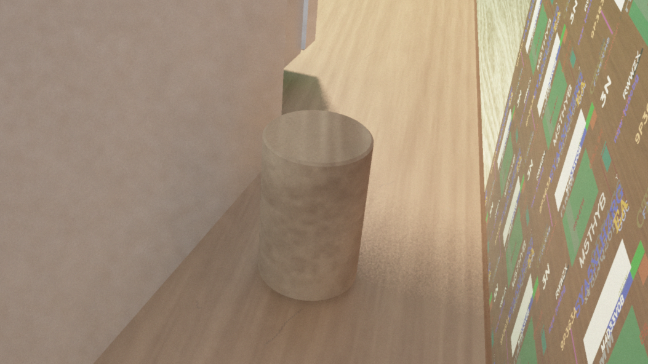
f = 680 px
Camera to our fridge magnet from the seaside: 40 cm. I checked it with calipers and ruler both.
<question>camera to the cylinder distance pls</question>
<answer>16.6 cm</answer>
